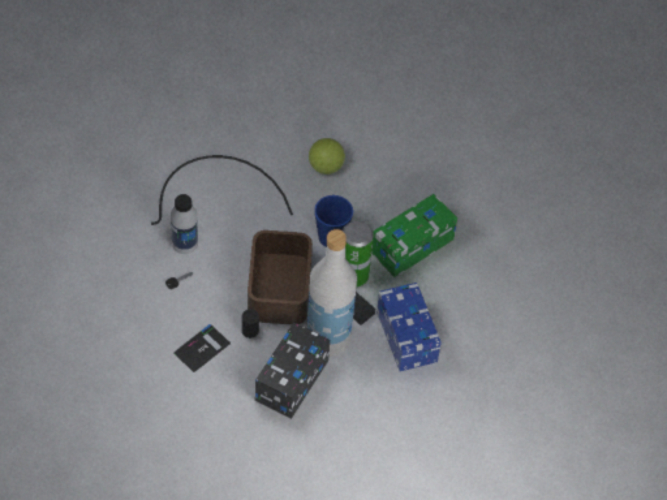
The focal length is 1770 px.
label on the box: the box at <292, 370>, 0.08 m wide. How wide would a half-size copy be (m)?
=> 0.04 m.
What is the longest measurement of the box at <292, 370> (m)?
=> 0.14 m.
